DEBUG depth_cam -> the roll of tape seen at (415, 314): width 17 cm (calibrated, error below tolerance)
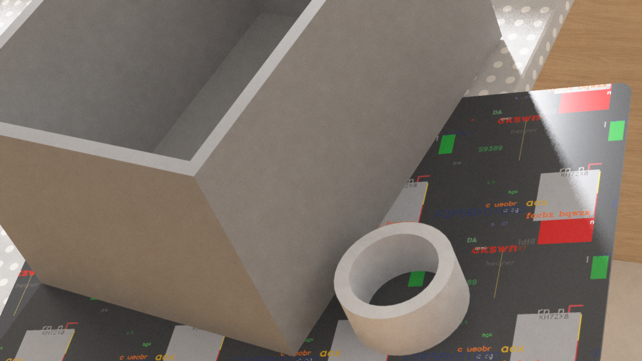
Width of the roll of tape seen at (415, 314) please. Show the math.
Actual size: about 17.0 cm (your figure)
So the width is 17.0 cm.
